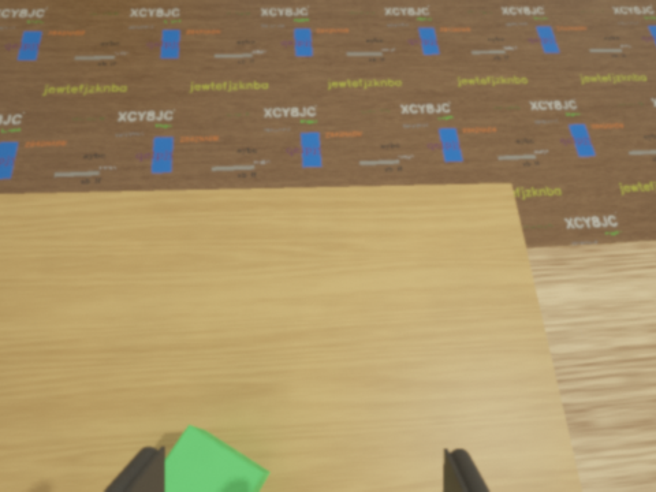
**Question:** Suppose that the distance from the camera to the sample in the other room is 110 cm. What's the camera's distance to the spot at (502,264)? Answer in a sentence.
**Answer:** Measured from the camera, the spot at (502,264) is 42 cm away.

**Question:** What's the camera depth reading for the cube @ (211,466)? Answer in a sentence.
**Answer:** The camera sees the cube @ (211,466) at a depth of 30 cm.

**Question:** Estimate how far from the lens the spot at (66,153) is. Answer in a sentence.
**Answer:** The spot at (66,153) sits 119.8 cm from the camera.

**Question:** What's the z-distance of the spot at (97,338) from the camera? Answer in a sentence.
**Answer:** The spot at (97,338) is at a depth of 38.6 cm.

